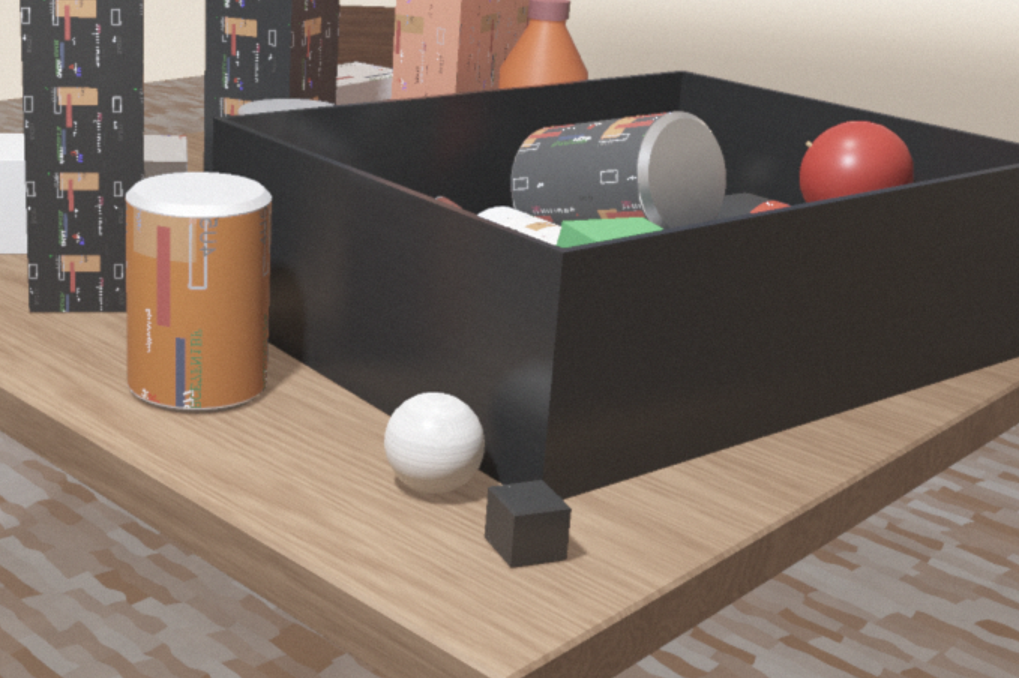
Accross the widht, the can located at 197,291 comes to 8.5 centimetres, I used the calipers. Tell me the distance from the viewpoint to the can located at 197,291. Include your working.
Real size ≈ 8.5 cm (from the question)
Edges: (126, 293), (267, 293)
Size in the image = 267 − 126 = 141 px
Focal length ≈ 1410 px
Depth = focal length × real size ÷ size in the image = 1410 × 8.5 ÷ 141 = 85.0 cm
